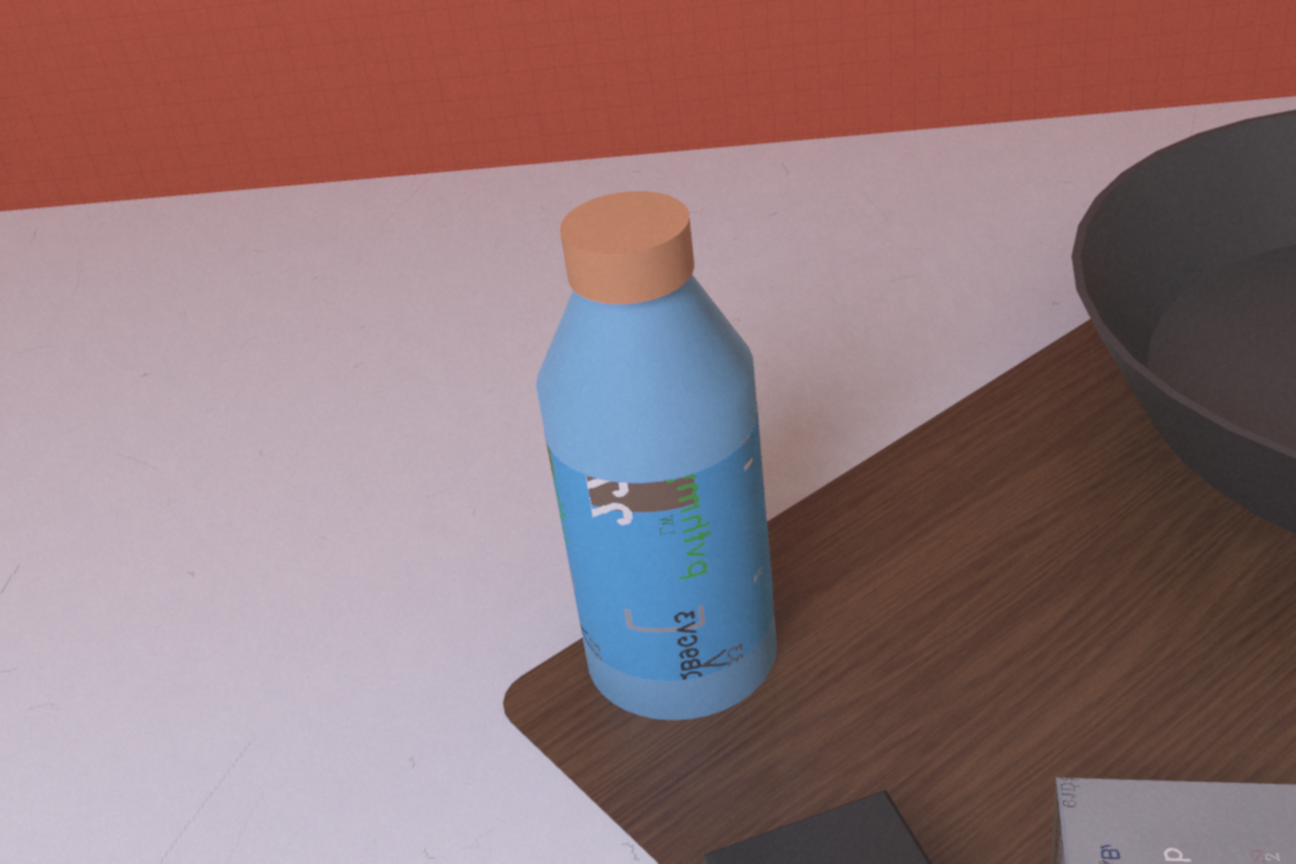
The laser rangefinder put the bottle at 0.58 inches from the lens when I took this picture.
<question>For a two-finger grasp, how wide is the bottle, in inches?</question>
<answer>Around 2 inches.</answer>
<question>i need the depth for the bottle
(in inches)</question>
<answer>That 0.58 inches doesn't fit this picture. I'd estimate 13.8 inches.</answer>
